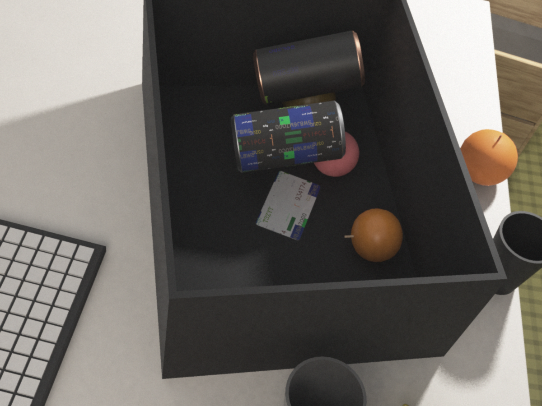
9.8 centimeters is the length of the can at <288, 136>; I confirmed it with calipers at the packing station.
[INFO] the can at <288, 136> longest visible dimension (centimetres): 9.8
